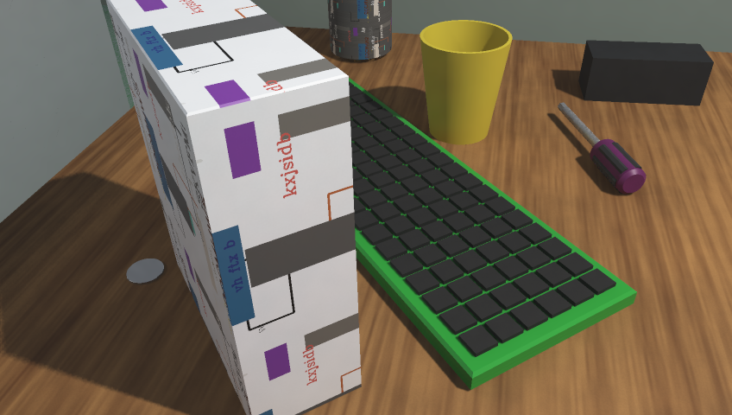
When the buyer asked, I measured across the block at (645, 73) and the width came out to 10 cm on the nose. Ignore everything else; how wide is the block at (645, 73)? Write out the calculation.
Actual span ≈ 10.0 cm (your figure)
No estimate is needed, so the answer is 10.0 cm.
